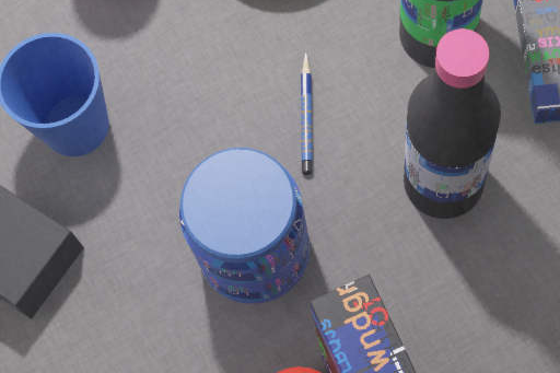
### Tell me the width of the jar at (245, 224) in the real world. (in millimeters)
79 mm

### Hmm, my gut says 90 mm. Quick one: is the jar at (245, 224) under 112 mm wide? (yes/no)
Yes

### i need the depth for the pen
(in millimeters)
963 mm

